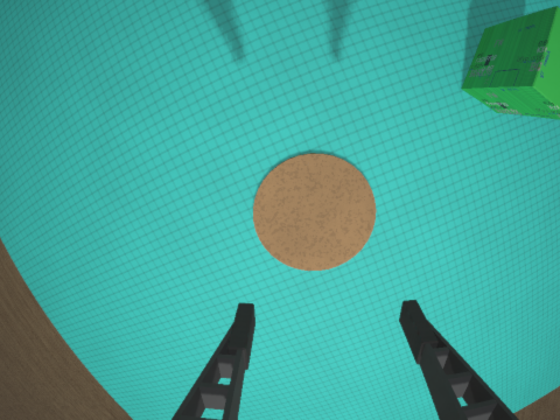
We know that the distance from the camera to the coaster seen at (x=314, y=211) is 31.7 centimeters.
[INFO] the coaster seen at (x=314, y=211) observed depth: 31.7 centimeters
